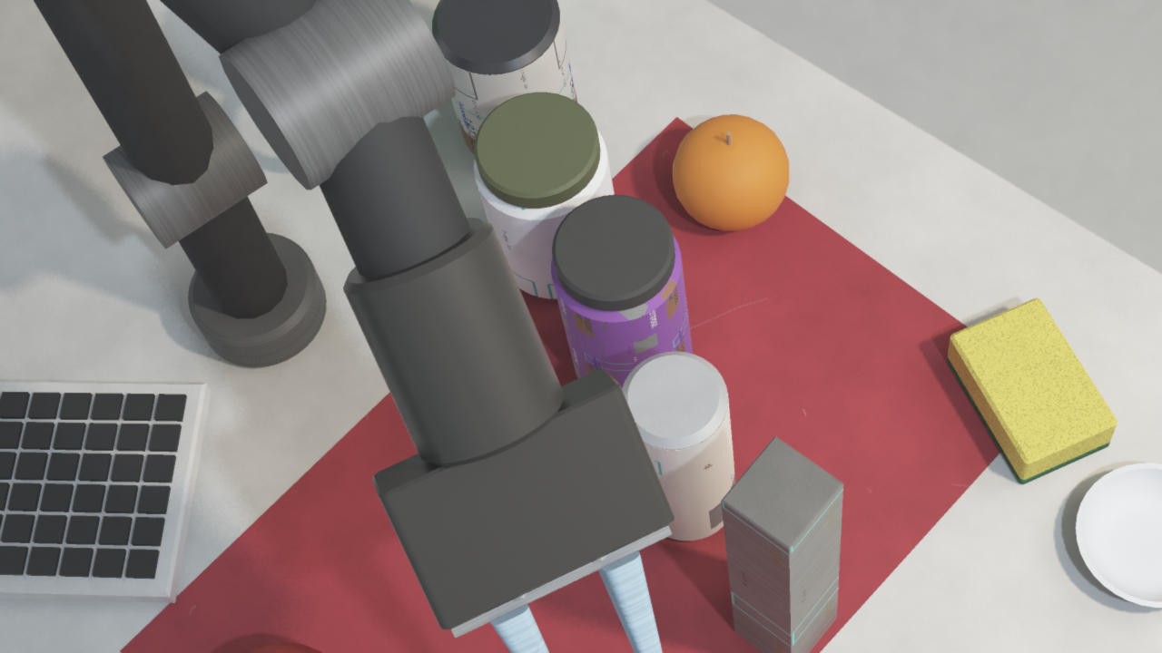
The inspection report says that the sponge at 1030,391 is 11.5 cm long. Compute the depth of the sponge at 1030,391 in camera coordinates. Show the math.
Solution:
Real span: about 11.5 cm (as stated)
Opposite edges: (989, 319), (1073, 461)
Apparent span = sqrt((1073 - 989)^2 + (461 - 319)^2) = 165 px
Focal length: about 1840 px
Distance from the camera = focal length * real span / apparent span = 1840 * 11.5 / 165 = 128.2 cm
